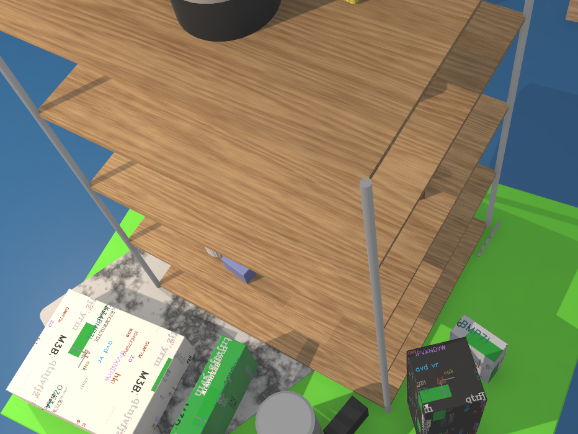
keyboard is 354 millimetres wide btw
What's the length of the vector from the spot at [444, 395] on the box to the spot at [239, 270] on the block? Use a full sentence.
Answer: Going straight from the spot at [444, 395] on the box to the spot at [239, 270] on the block covers 296 millimetres.
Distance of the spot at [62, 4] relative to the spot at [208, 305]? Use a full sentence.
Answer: The direct distance between the spot at [208, 305] and the spot at [62, 4] works out to 570 millimetres.
